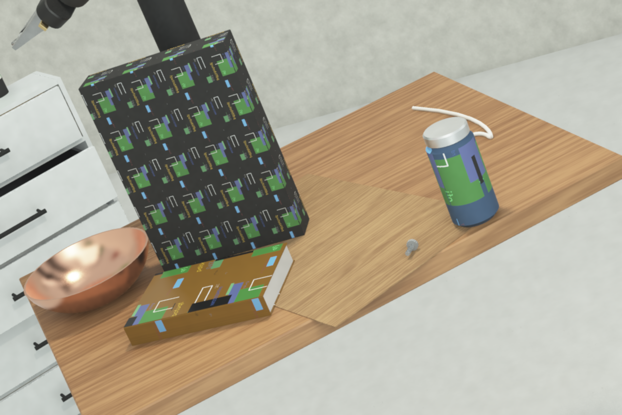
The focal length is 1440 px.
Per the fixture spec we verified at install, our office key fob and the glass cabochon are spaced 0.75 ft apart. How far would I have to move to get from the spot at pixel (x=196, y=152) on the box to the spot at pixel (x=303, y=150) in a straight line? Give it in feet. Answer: Roughly 1.1 ft.
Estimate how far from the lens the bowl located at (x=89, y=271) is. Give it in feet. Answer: 6.7 ft from the camera.
